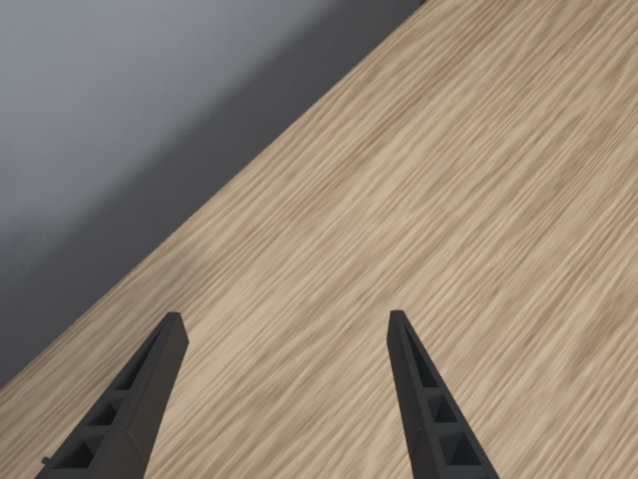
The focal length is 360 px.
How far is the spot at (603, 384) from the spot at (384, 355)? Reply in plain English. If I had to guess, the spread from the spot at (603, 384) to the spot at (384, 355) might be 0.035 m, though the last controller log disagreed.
The distance from the spot at (603, 384) to the spot at (384, 355) is 0.123 m.

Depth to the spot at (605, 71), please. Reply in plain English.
The depth at the spot at (605, 71) is 0.266 m.

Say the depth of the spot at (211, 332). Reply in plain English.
The spot at (211, 332) sits 0.227 m from the camera.

